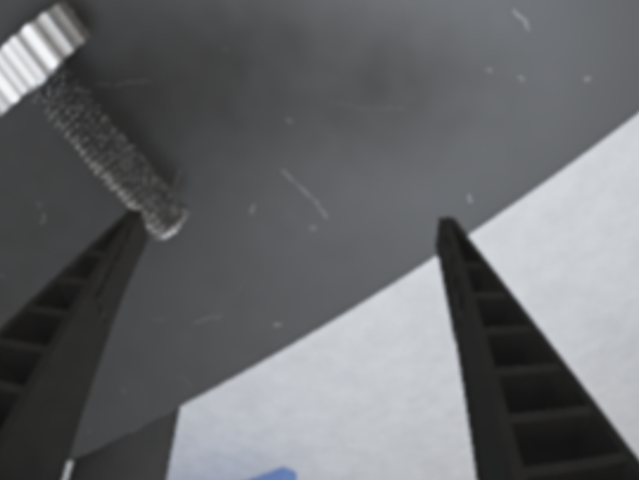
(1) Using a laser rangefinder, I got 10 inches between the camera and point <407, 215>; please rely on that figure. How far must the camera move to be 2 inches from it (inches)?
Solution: It works out to 8 inches.
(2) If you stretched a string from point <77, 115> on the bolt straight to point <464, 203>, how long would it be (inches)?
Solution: The straight-line distance between point <77, 115> on the bolt and point <464, 203> is 6.8 inches.
